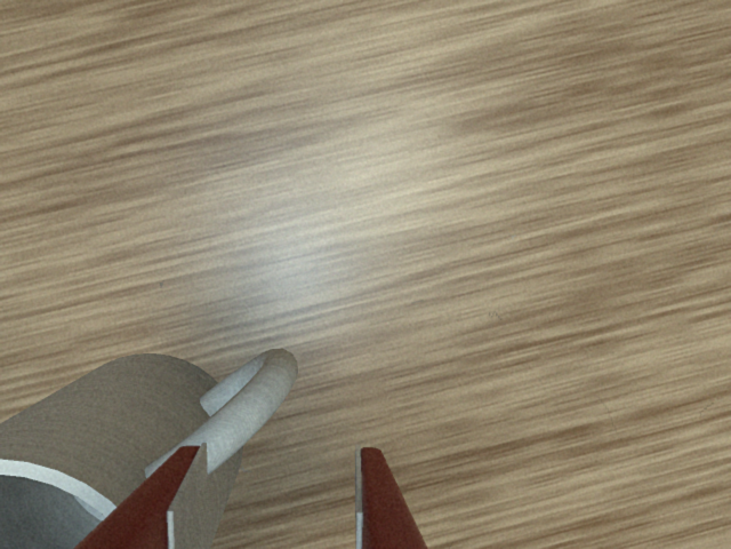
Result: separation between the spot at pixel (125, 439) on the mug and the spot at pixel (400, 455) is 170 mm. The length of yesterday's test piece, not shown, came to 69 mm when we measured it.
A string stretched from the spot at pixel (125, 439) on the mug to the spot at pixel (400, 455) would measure 170 mm.
